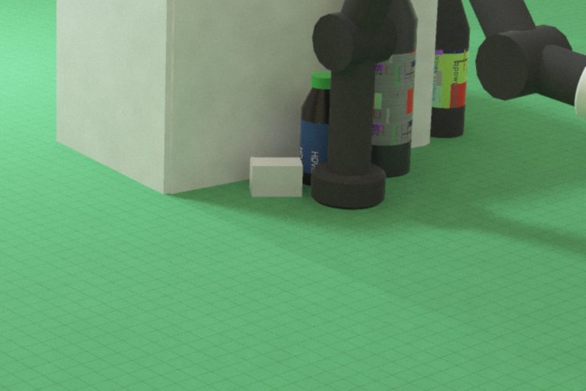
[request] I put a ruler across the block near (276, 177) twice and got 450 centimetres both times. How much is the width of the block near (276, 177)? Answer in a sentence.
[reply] Roughly 6 centimetres. The 450 centimetres figure must have the wrong number or unit.
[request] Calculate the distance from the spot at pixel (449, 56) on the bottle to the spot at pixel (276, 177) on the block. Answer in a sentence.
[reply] It comes to 35 centimetres.
